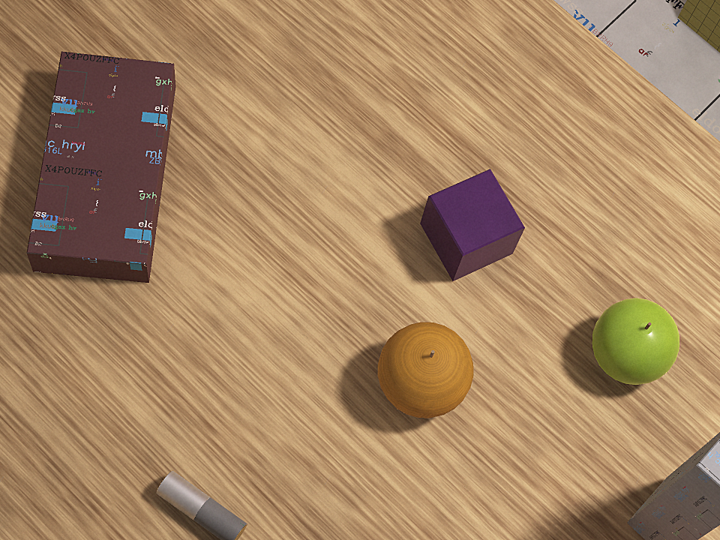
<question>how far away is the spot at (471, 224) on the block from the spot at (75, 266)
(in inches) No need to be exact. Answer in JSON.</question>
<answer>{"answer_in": 12}</answer>
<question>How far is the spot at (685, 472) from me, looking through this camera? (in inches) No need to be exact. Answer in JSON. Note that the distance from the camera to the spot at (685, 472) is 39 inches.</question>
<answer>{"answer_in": 39}</answer>
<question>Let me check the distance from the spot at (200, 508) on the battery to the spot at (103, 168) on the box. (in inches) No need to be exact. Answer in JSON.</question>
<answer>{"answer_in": 11}</answer>
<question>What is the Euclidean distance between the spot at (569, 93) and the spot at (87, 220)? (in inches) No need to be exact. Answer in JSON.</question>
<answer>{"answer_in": 17}</answer>
